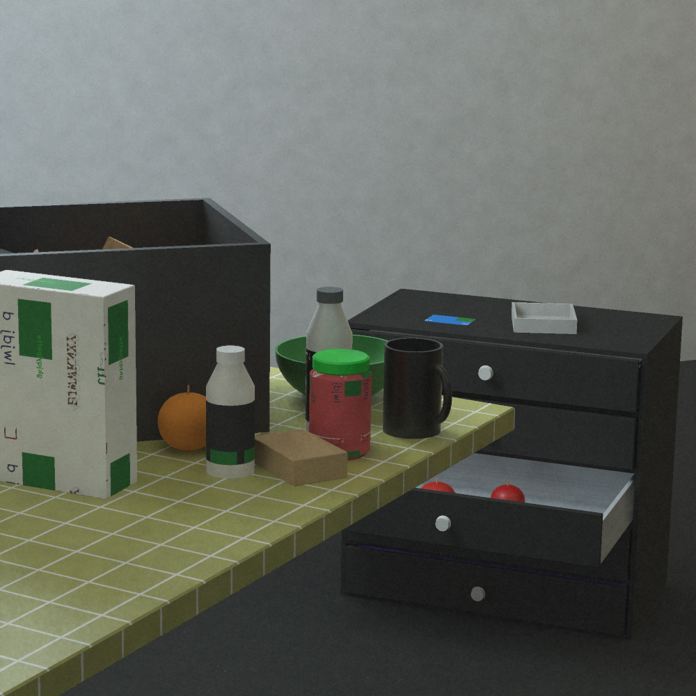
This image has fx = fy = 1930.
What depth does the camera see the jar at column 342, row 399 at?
approximately 2.1 meters
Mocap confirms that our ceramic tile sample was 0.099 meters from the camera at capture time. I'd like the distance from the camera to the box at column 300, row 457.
approximately 2.03 meters
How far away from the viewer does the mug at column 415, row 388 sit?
approximately 2.19 meters
